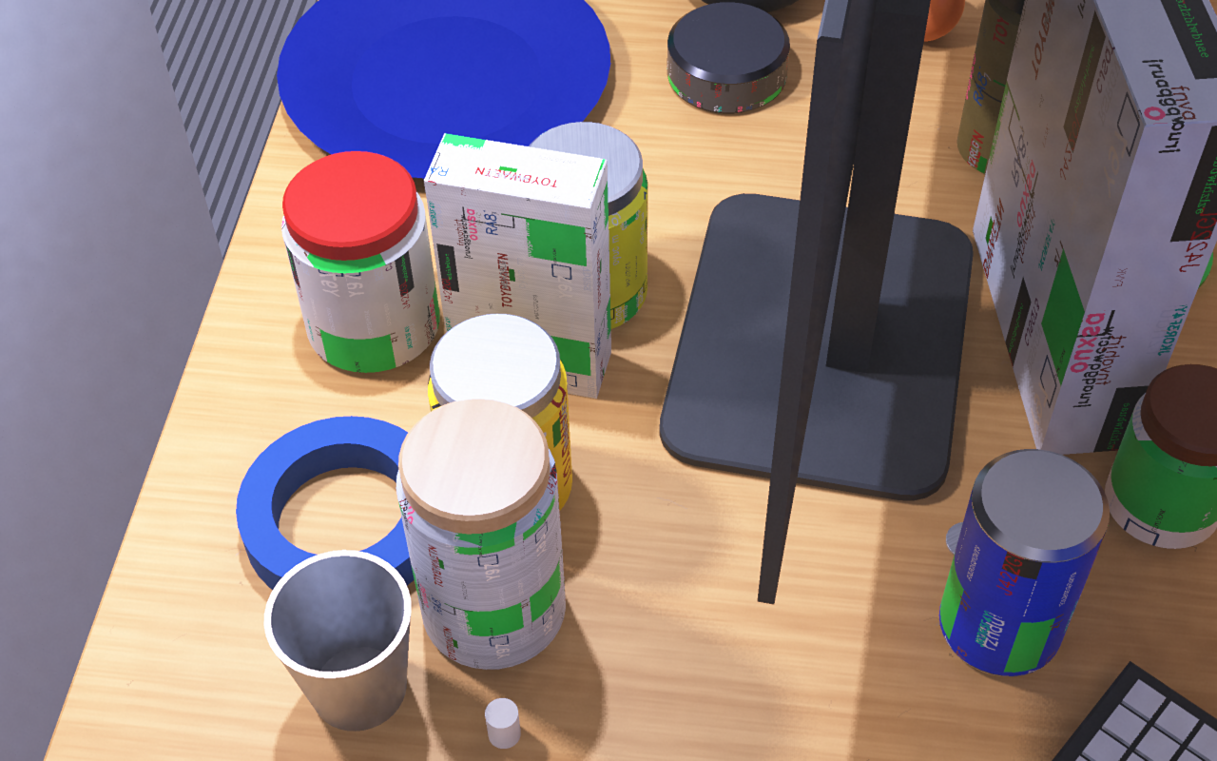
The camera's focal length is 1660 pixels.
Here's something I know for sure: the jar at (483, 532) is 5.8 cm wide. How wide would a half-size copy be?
2.9 cm
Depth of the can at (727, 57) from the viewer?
86.8 cm
